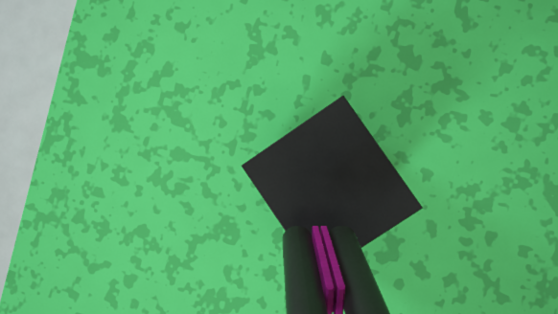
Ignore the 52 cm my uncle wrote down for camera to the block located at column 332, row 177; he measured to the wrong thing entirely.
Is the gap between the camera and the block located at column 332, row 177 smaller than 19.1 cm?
Yes.
